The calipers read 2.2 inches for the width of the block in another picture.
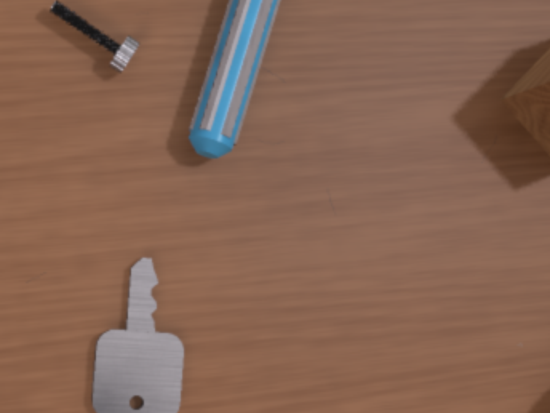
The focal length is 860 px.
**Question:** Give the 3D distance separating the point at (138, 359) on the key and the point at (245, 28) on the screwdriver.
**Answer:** approx. 3.7 inches

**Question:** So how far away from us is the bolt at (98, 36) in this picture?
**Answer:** approx. 9 inches

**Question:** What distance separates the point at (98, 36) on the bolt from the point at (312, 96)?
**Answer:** approx. 2.5 inches

